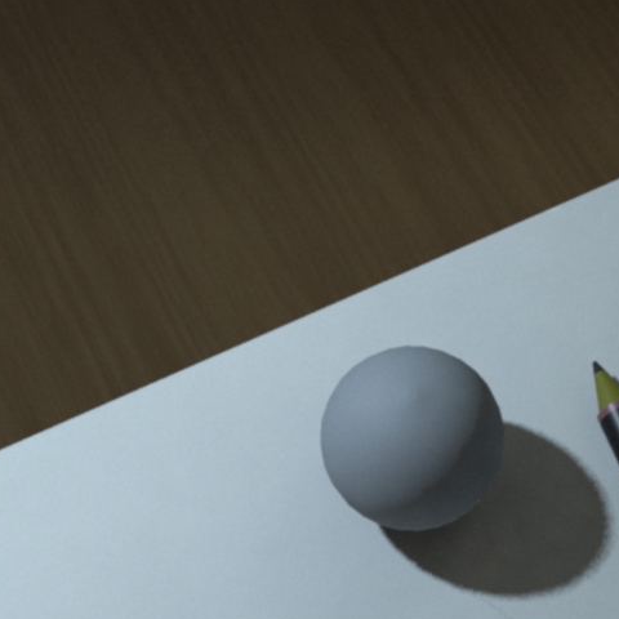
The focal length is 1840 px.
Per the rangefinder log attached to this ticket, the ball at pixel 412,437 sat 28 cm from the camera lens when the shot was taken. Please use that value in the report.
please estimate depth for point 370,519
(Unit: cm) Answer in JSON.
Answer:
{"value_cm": 29.2}
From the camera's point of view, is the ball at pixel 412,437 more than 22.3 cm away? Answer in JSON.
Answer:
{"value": true}
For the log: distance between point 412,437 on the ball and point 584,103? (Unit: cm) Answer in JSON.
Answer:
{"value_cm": 76.7}
